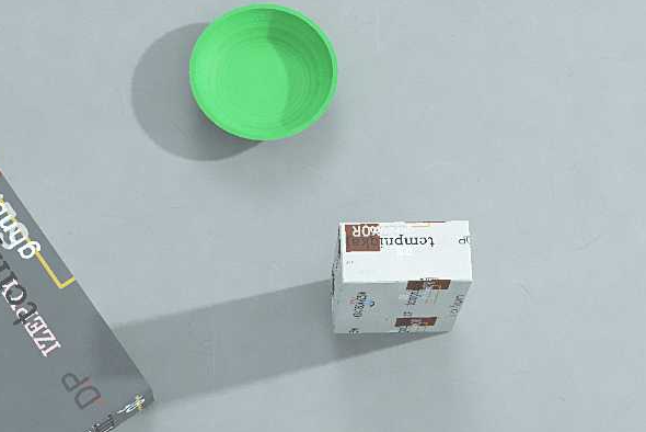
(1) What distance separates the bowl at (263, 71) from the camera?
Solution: 1.024m
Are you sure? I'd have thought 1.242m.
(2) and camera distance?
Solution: 1.024m
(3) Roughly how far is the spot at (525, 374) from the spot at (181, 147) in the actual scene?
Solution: 0.233m
